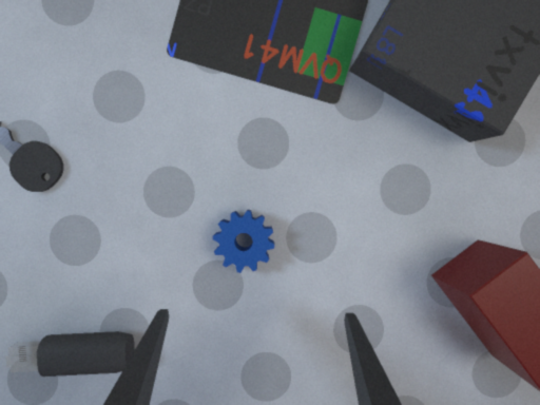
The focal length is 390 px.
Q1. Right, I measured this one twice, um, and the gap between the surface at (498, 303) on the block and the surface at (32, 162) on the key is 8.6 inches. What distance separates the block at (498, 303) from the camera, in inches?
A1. Approximately 6.2 inches

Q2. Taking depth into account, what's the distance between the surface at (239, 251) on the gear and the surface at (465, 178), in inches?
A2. Approximately 4.6 inches

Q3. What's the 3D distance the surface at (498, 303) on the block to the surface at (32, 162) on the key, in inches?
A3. 8.6 inches

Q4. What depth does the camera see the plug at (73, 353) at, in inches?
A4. Approximately 7.1 inches

